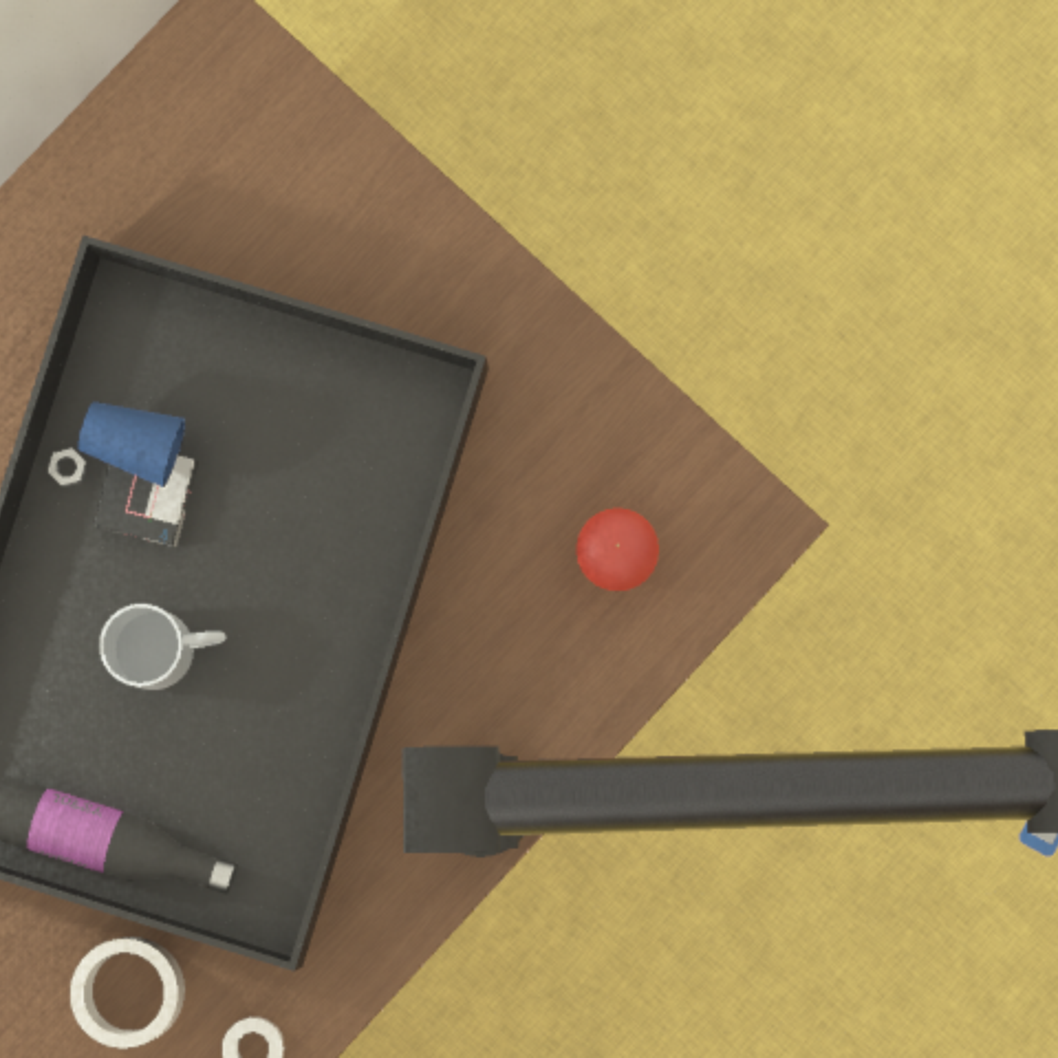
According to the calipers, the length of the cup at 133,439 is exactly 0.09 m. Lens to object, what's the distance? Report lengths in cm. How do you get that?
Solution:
True size = 9.0 cm, as given
Edge pixels: (83, 423), (177, 454)
Size in the image = √((177 - 83)² + (454 - 423)²) = 99 px
Focal length ≈ 2950 px
Distance from the camera = focal length · true size / size in the image = 2950 · 9.0 / 99 = 268.2 cm
